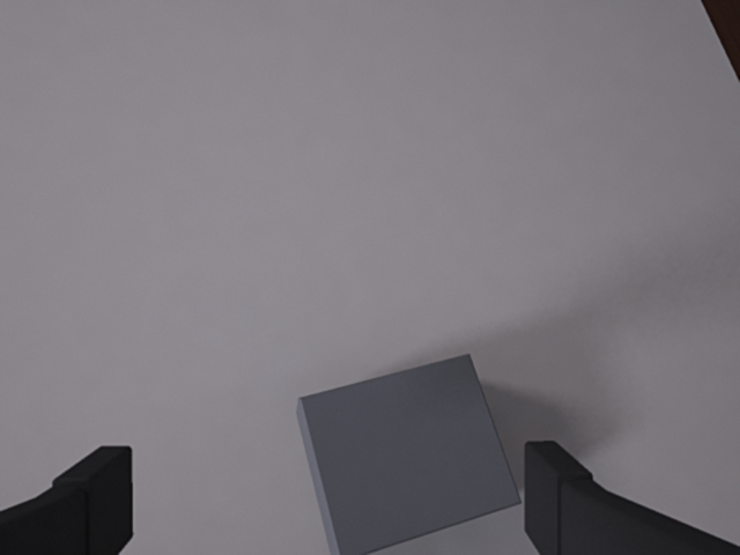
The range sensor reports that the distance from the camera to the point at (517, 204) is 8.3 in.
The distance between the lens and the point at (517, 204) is 8.3 in.
